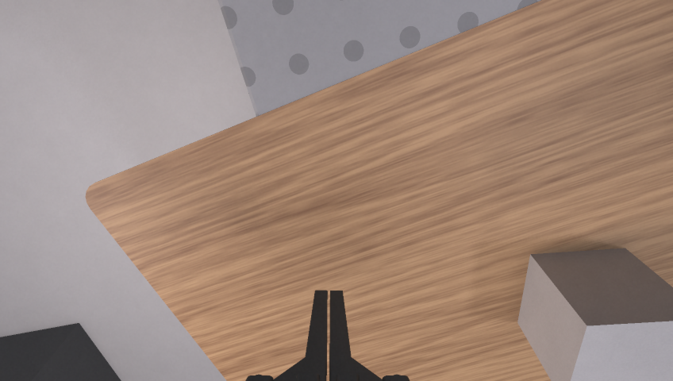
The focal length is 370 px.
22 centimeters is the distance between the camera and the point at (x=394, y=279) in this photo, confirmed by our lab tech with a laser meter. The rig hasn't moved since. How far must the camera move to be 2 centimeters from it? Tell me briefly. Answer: That comes to 20 centimeters.
